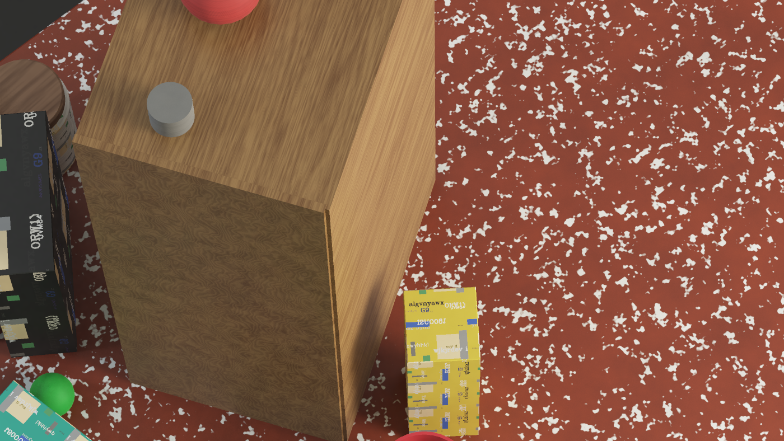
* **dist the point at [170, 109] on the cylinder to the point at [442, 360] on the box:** 0.45 metres
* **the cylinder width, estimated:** 0.04 metres
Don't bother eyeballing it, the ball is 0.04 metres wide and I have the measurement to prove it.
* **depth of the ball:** 3.15 metres
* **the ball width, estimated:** 0.04 metres
